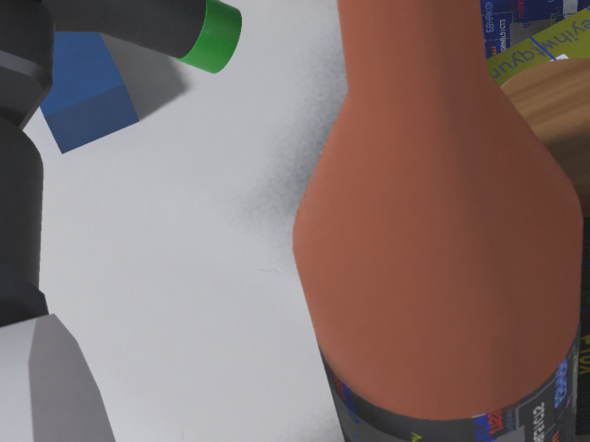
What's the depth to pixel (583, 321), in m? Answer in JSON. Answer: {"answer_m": 0.398}
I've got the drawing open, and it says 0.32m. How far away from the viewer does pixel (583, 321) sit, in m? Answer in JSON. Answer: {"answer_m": 0.32}
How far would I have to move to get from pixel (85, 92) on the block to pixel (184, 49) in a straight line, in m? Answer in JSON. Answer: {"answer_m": 0.103}
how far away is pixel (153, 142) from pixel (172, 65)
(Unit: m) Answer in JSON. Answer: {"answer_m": 0.045}
